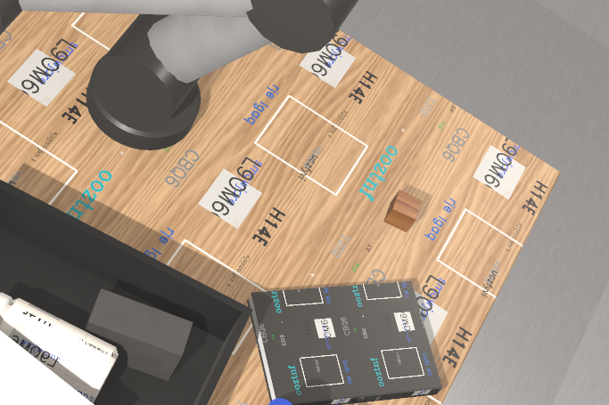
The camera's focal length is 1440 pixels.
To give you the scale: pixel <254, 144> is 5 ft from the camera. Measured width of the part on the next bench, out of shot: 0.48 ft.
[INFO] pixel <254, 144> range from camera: 5 ft.
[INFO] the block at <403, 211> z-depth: 5 ft.
